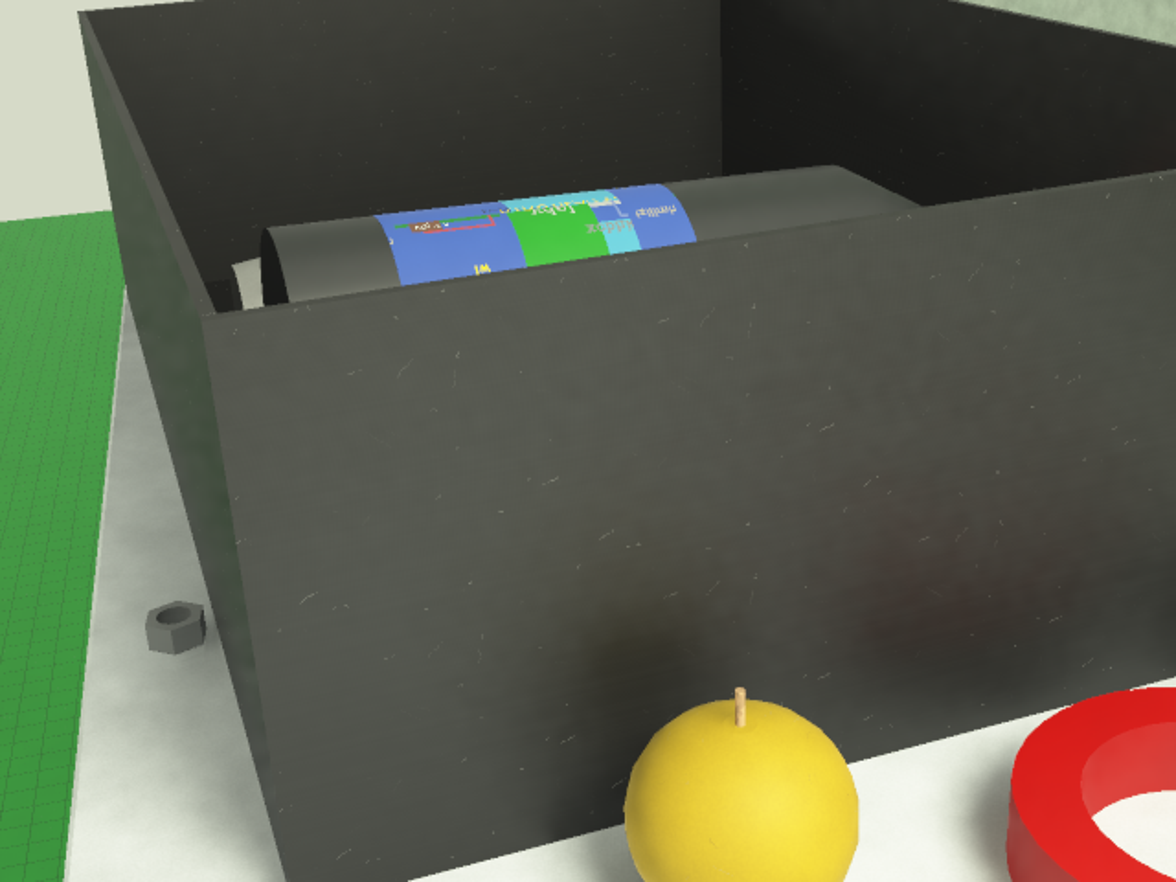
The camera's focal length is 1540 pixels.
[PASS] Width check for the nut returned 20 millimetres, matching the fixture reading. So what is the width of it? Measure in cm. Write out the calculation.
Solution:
Real size ≈ 2.0 cm, as given
So the width is 2.0 cm.
